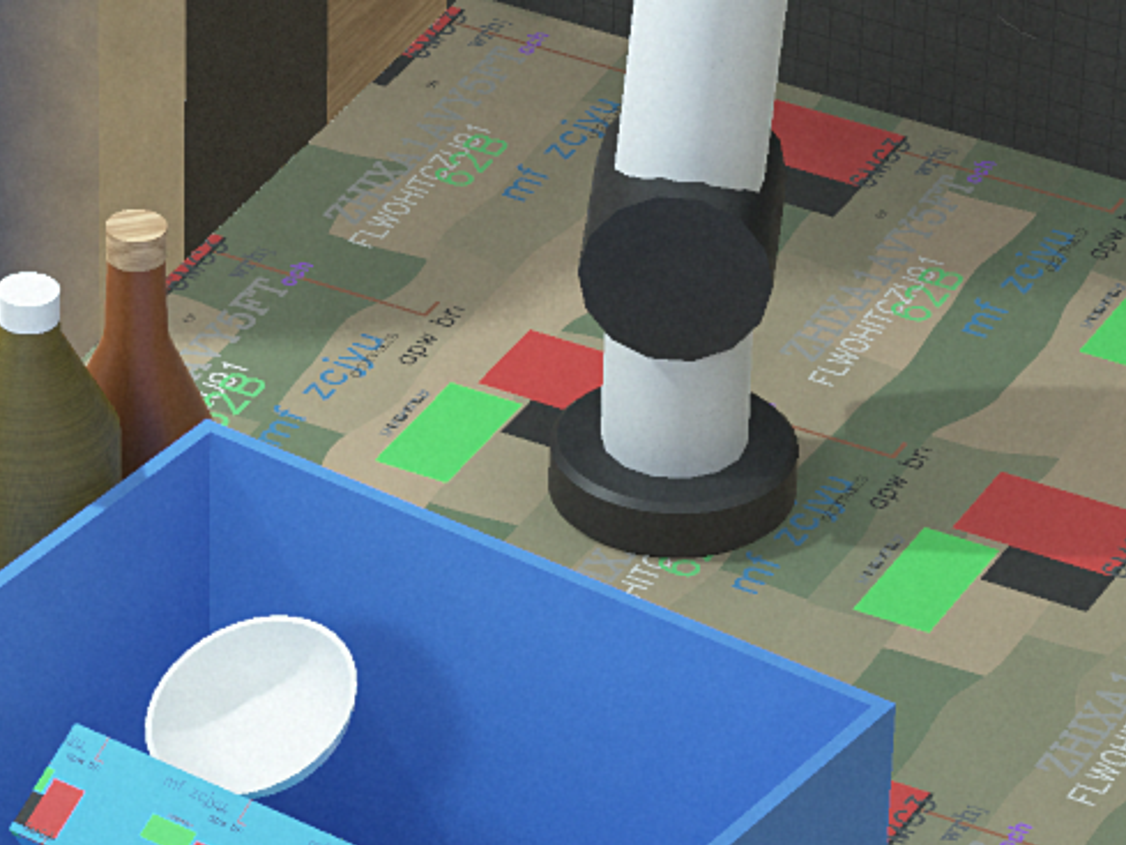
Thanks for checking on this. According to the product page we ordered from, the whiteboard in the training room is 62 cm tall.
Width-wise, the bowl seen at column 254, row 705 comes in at 9 cm.
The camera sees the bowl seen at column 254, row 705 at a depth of 408 cm.
